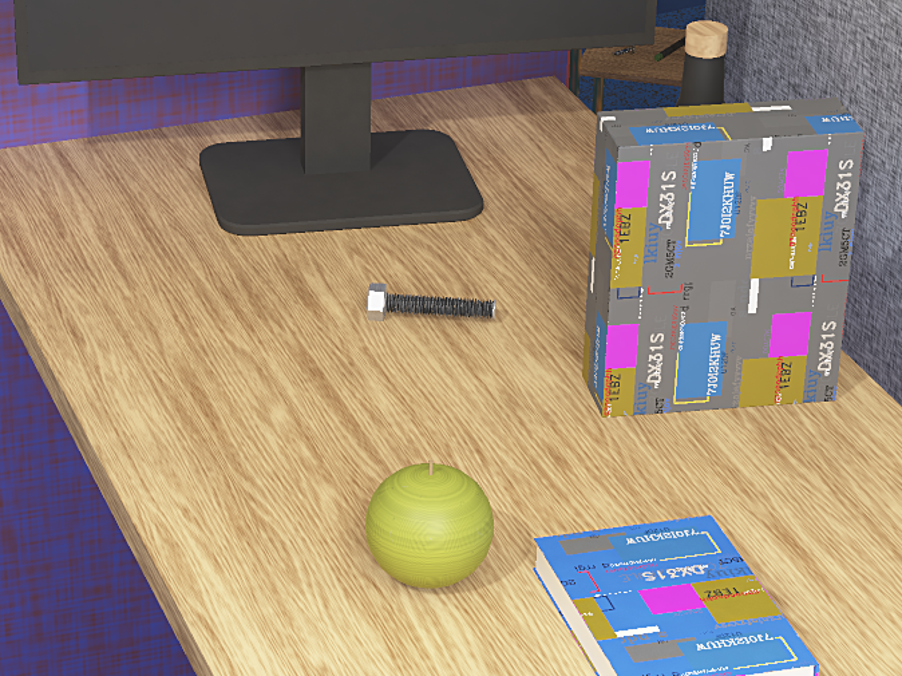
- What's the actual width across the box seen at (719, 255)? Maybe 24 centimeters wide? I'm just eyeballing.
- approximately 18 centimeters
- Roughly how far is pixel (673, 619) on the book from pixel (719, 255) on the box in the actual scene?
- approximately 33 centimeters
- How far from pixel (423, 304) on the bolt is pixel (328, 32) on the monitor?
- approximately 28 centimeters
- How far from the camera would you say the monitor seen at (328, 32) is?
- approximately 231 centimeters
